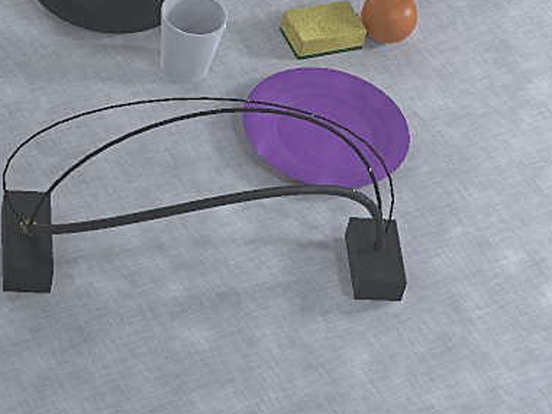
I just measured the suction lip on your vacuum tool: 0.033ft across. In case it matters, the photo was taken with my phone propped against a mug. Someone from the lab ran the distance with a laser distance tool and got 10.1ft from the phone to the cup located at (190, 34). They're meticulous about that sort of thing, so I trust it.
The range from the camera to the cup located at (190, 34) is 10.1ft.
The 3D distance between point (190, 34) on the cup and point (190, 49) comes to 0.1ft.
